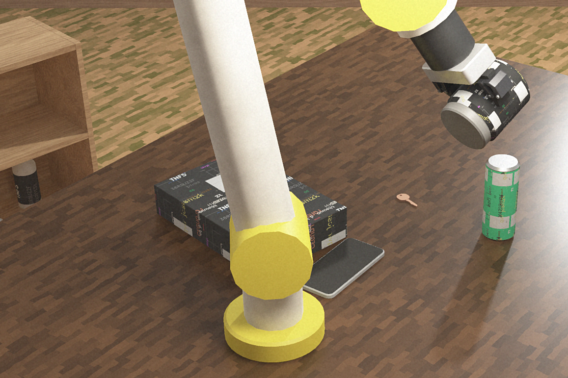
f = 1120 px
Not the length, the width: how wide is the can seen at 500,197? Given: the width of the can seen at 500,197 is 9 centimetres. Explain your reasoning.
Real size = 9.0 cm (your figure)
There's nothing to calculate: the width is 9.0 cm.
